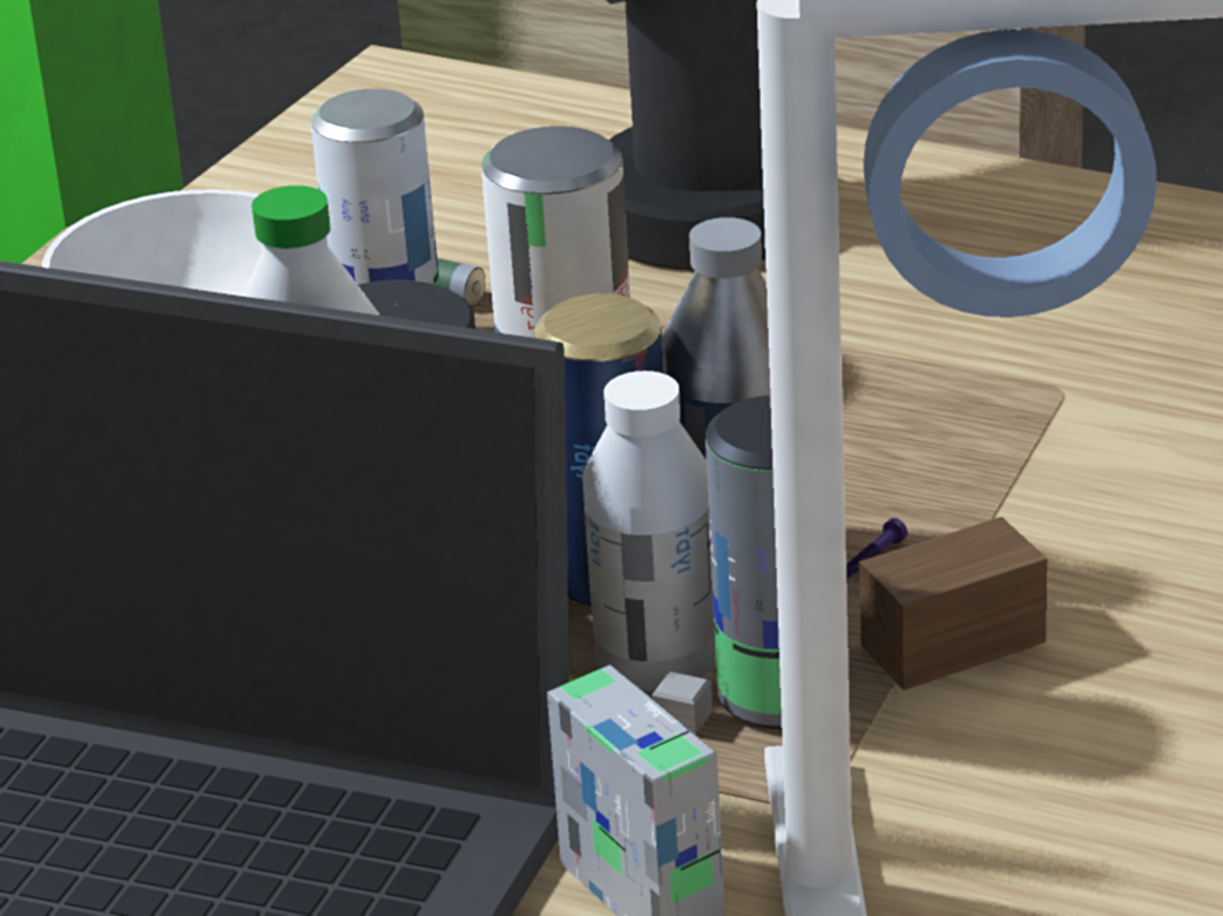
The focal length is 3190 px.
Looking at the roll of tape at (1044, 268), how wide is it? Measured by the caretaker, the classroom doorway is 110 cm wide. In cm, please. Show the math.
Distance from the camera ≈ 105.6 cm
Edge pixels: (870, 207), (1147, 138)
Apparent size = √((1147 − 870)² + (207 − 138)²) = 285 px
Actual size = distance from the camera × apparent size / focal length = 105.6 × 285 / 3190 = 9.4 cm
